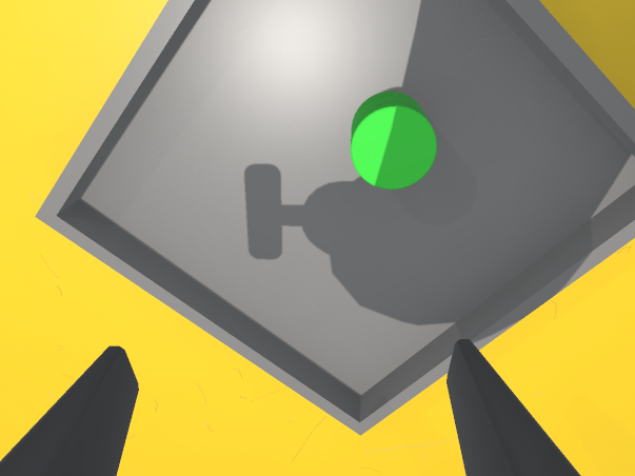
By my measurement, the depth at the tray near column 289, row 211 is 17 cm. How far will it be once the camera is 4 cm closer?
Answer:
13 cm.
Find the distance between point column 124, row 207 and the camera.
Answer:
17.5 cm.
